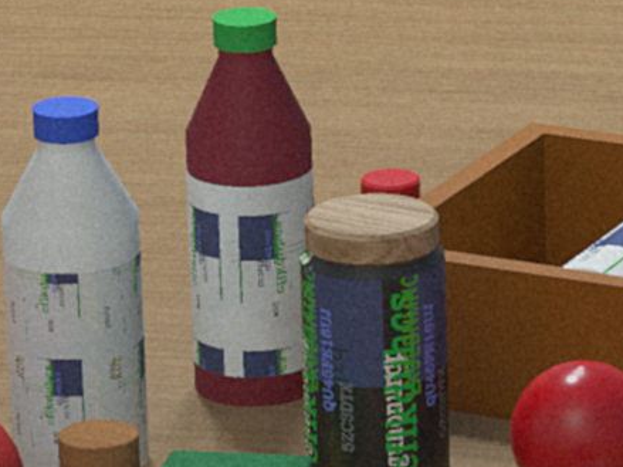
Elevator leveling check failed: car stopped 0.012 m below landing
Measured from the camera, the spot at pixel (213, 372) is 3 m away.
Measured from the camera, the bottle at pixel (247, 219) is 2.97 m away.
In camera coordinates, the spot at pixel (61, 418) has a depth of 2.9 m.
